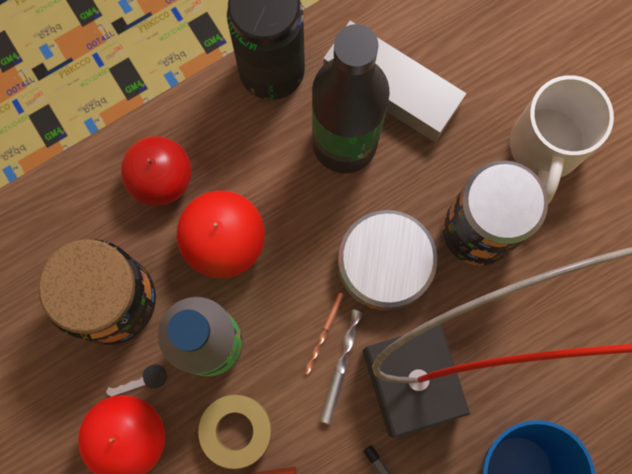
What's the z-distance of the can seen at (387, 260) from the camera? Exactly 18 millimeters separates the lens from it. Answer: It looks closer to 793 millimeters, so I'd double-check that 18 millimeters.
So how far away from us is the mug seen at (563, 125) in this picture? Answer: Approximately 847 millimeters.
